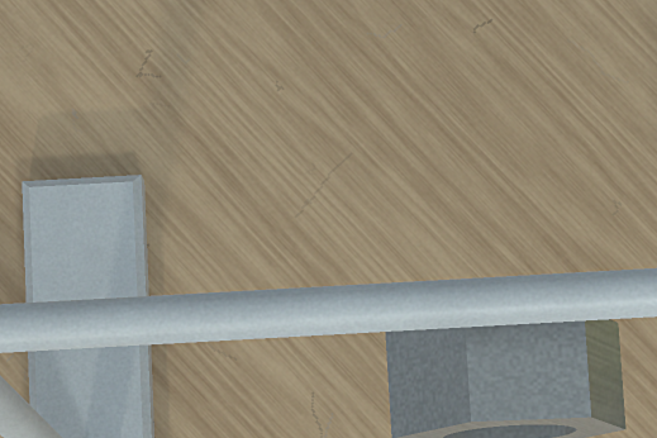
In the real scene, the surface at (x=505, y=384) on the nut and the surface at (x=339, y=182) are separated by 27.7 centimetres, point to point.
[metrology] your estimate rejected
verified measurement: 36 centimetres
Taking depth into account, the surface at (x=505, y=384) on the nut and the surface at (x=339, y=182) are 36 centimetres apart.
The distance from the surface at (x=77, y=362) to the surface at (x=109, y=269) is 3.2 centimetres.
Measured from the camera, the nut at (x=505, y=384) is 84.9 centimetres away.
